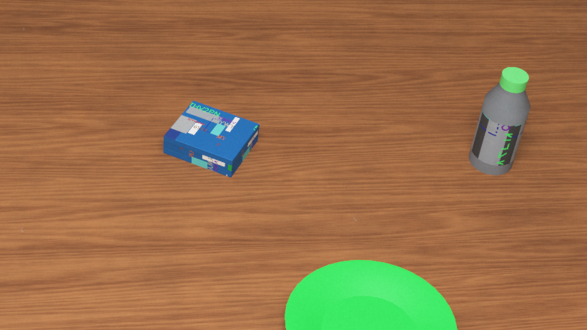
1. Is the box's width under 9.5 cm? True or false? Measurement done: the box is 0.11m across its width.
False.
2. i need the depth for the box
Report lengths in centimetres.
158.1
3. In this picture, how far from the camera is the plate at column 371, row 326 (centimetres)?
142
